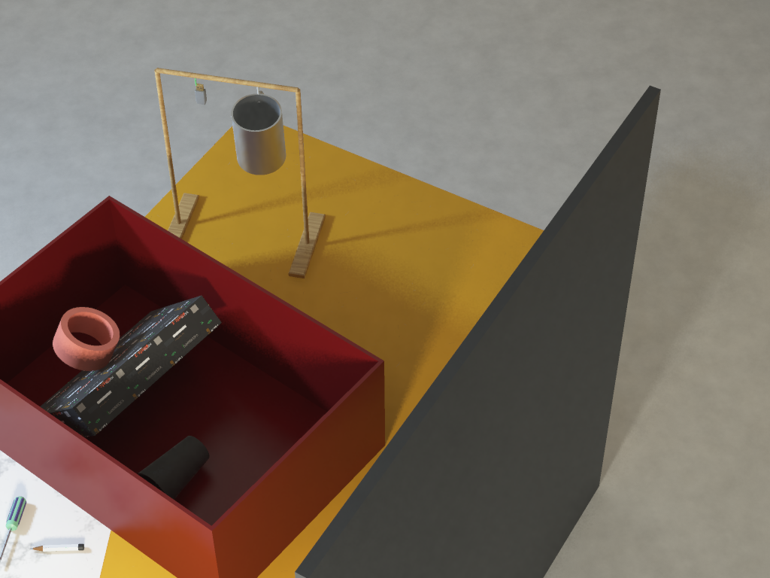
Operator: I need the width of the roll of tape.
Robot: 0.3 ft.
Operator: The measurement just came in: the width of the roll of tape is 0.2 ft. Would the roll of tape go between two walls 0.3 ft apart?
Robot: Yes.
